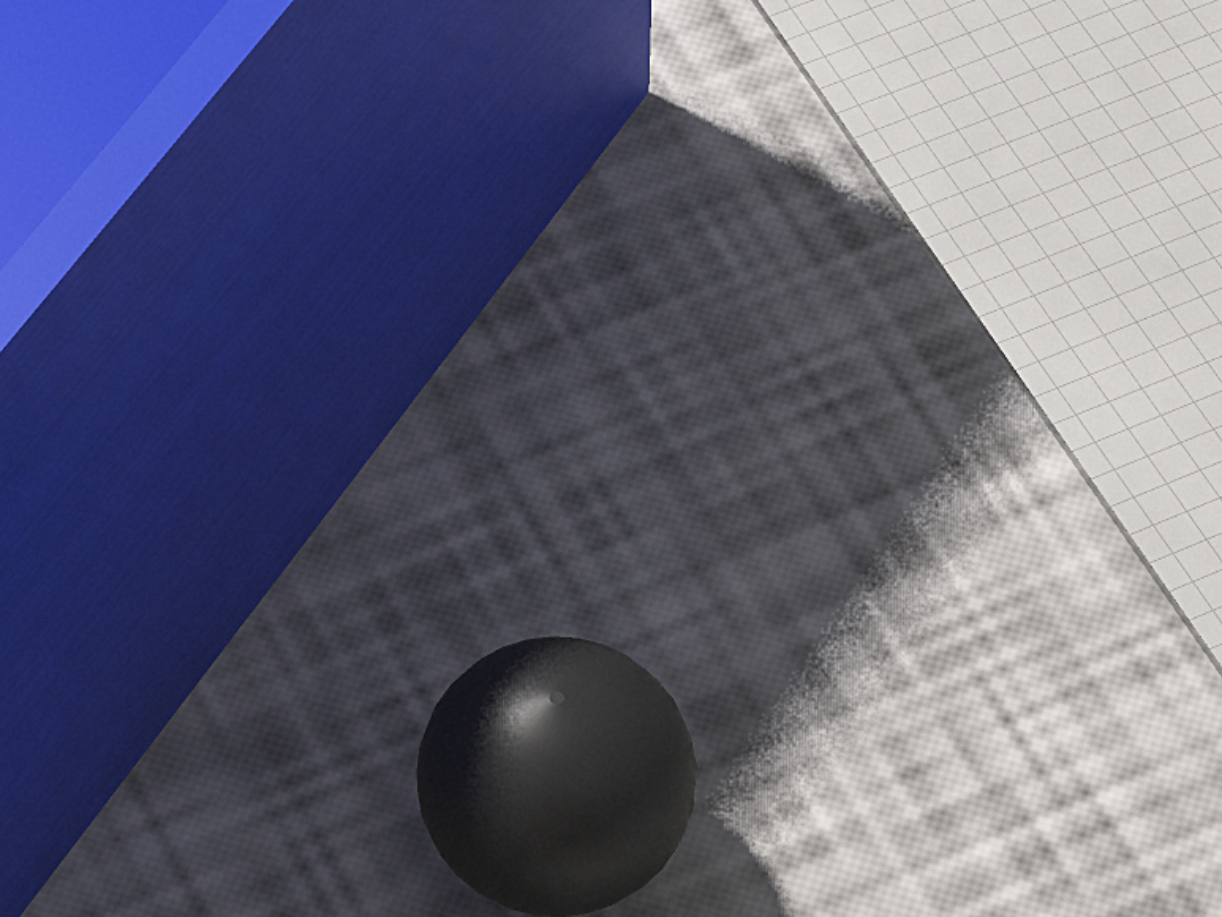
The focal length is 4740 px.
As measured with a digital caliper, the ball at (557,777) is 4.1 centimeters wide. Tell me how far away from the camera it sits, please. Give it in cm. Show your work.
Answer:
Physical size ≈ 4.1 cm, as given
Opposite edges: (418, 776), (694, 776)
Size in the image = 694 - 418 = 276 px
Distance from the camera = focal length · physical size / size in the image = 4740 · 4.1 / 276 = 70.4 cm
